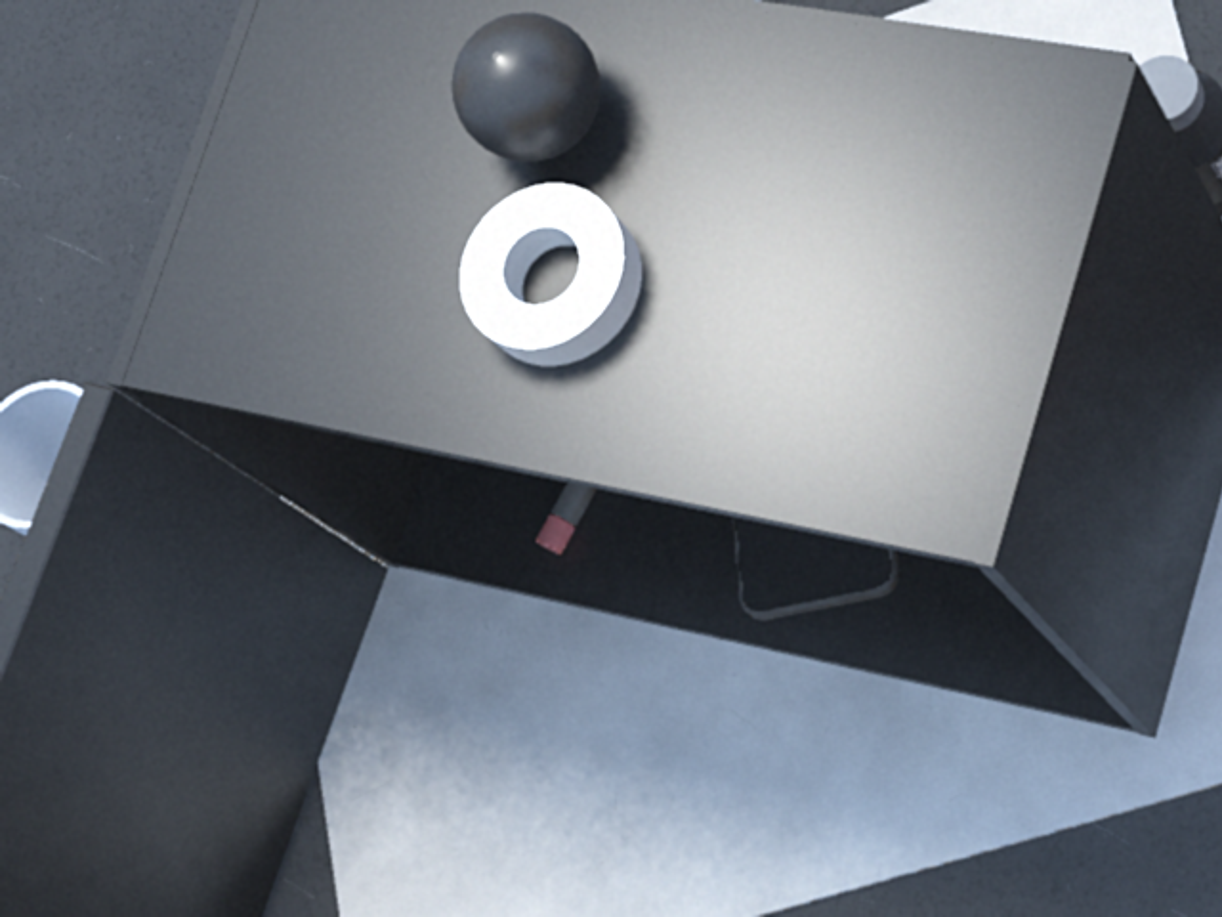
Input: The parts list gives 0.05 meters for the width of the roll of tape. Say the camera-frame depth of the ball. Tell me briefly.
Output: 0.93 meters from the camera.
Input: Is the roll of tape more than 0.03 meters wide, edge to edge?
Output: Yes
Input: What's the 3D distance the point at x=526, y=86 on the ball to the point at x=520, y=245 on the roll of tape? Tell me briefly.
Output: Straight line: 0.05 meters.
